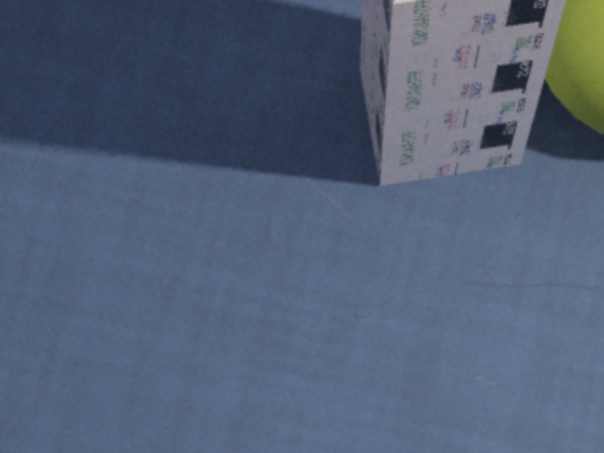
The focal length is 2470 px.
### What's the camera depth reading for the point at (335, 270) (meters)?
0.764 m

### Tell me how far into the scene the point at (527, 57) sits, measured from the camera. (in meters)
0.661 m

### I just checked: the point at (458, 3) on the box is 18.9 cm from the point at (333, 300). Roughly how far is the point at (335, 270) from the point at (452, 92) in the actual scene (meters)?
0.109 m

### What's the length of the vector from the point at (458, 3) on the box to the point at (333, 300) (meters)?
0.189 m

